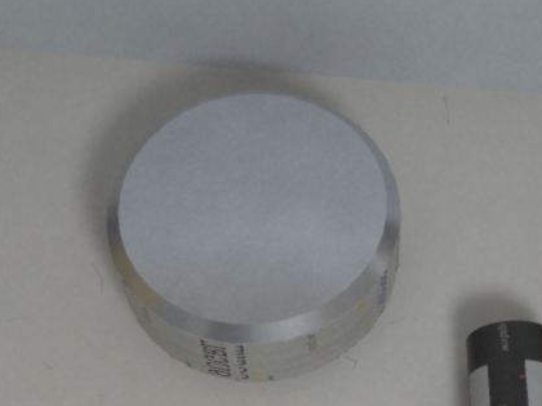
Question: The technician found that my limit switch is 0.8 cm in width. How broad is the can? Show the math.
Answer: Depth ≈ 36.8 cm
Opposite edges: (107, 236), (399, 236)
Size in pixels = 399 - 107 = 292 px
Focal length ≈ 1290 px
True size = depth * size in pixels / focal length = 36.8 * 292 / 1290 = 8.3 cm
